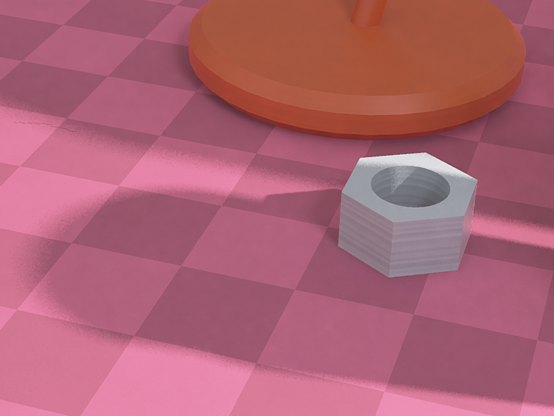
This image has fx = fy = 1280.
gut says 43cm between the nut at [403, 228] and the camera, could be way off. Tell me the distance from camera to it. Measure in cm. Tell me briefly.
Estimated at 38.3cm.
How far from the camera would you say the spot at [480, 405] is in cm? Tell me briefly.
34.4cm from the camera.
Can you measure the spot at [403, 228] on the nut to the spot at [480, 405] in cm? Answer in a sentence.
That's roughly 6.3cm.
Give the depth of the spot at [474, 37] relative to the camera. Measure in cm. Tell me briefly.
49.9cm or so.
